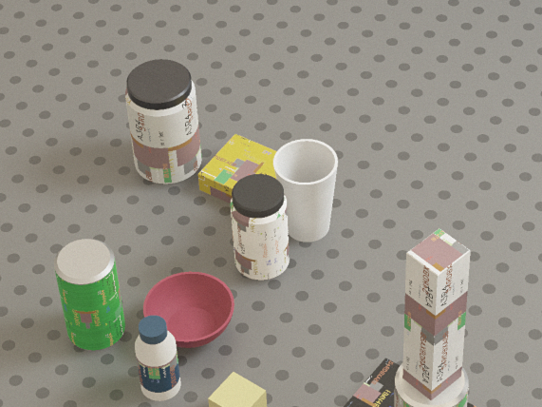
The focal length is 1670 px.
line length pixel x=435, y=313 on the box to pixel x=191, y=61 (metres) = 0.75
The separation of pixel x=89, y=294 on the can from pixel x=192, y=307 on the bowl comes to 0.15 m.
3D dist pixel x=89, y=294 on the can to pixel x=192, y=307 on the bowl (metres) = 0.15
